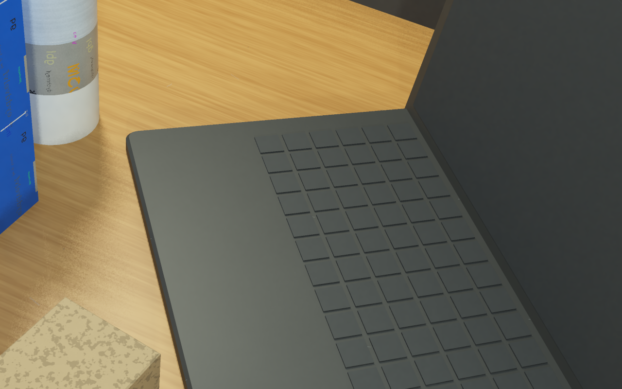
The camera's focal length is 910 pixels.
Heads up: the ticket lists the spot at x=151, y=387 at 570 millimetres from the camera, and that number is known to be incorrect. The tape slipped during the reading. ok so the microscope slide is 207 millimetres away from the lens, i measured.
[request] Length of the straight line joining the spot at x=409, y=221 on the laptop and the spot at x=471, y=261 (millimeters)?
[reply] Roughly 46 millimetres.
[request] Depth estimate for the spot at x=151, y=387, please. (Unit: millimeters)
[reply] Roughly 406 millimetres from the viewpoint.
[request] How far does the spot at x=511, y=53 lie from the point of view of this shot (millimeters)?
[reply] About 526 millimetres.
